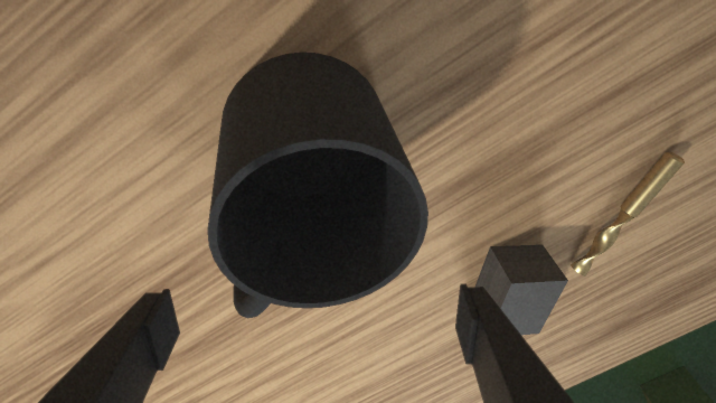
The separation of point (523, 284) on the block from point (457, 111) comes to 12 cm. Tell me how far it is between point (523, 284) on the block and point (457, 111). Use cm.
12 centimetres
